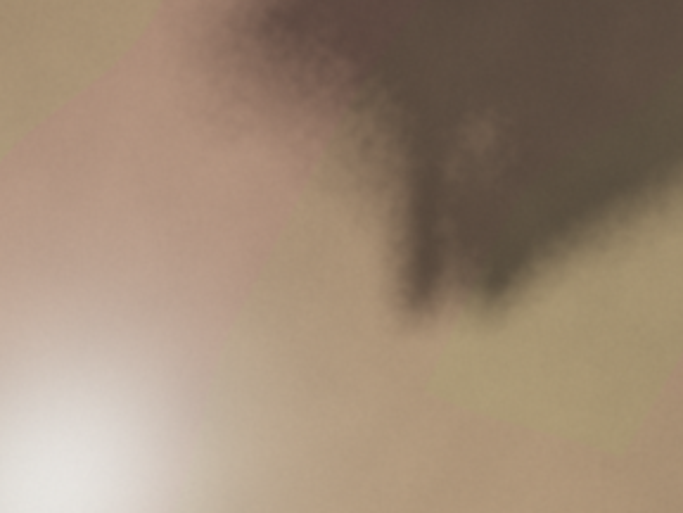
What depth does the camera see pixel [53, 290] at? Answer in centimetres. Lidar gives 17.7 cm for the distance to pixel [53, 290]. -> 17.7 centimeters
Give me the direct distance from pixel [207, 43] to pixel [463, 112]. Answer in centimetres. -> 4.5 centimeters
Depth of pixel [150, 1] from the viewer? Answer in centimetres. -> 16.7 centimeters
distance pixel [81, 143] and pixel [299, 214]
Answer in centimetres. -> 3.9 centimeters
